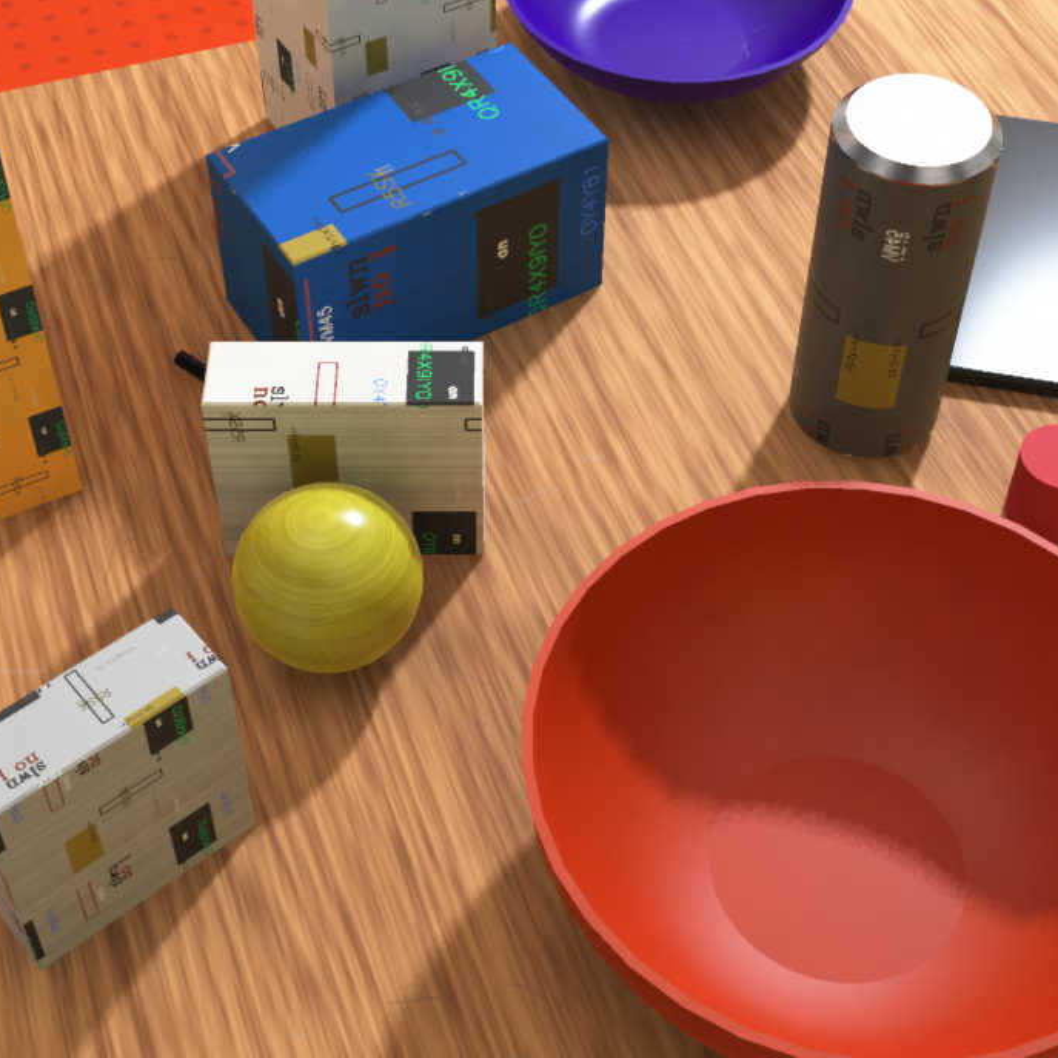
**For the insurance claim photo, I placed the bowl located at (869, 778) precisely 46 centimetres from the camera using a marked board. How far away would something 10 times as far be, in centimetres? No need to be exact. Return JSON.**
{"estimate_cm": 460}

